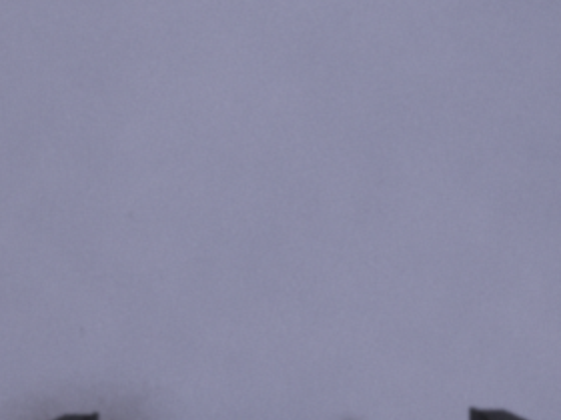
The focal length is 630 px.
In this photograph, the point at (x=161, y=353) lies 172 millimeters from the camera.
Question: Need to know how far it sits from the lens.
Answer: That's given as 172 millimeters.

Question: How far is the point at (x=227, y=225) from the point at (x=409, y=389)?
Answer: It comes to 66 millimeters.

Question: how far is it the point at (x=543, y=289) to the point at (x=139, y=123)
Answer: Straight line: 117 millimeters.

